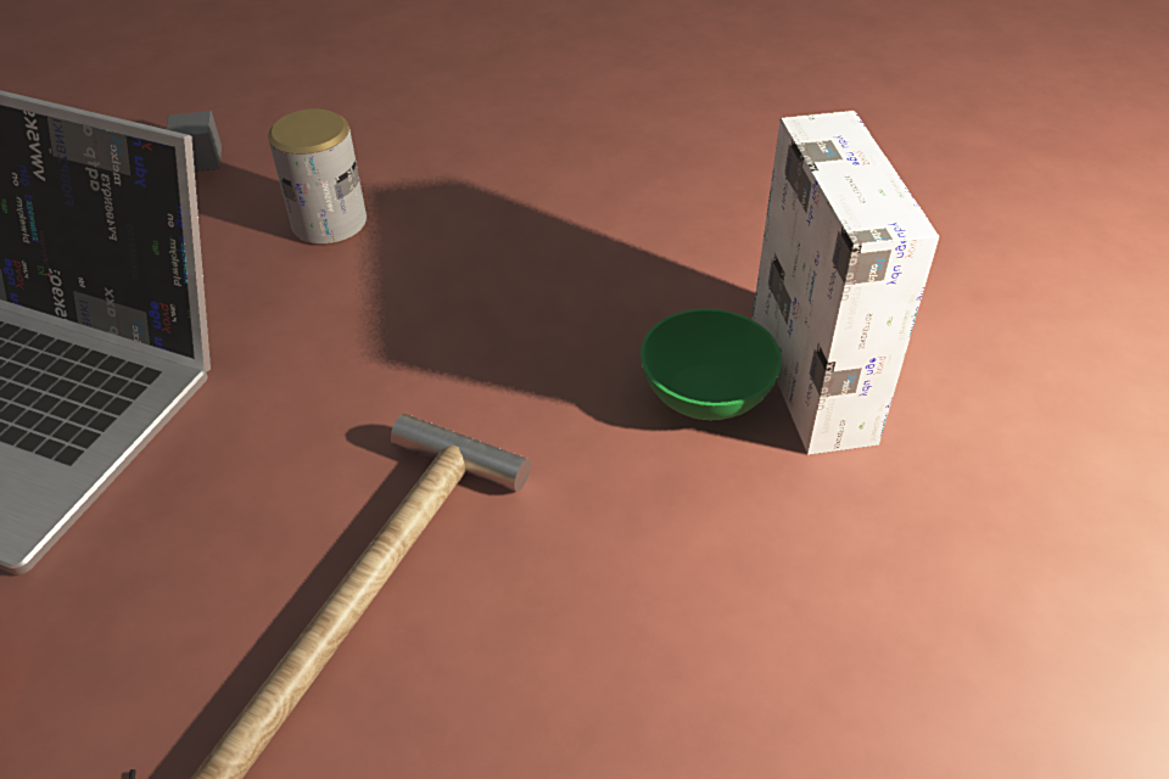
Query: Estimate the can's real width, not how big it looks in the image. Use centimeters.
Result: 7.1
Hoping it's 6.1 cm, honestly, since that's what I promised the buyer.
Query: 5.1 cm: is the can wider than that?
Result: Yes
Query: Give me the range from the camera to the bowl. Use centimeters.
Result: 88.6
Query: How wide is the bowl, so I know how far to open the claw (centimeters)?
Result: 11.2
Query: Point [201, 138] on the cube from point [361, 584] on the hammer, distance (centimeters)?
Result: 59.4
